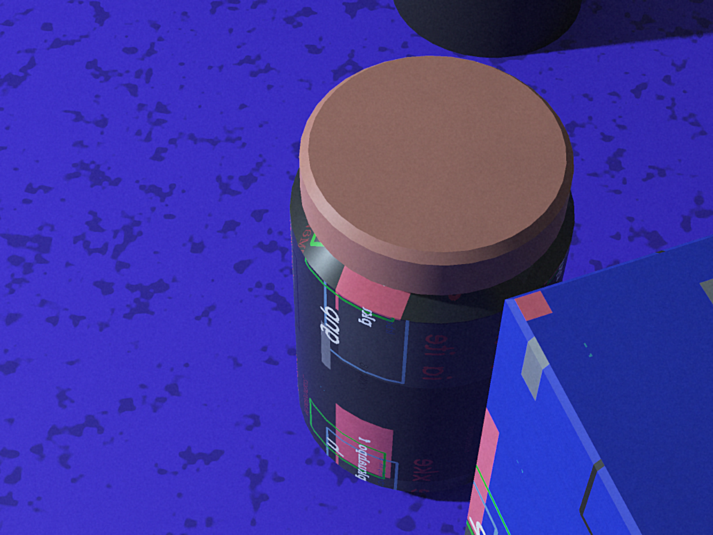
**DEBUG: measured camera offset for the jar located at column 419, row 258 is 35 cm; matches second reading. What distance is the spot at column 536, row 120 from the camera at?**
38 cm

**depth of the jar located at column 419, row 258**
35 cm

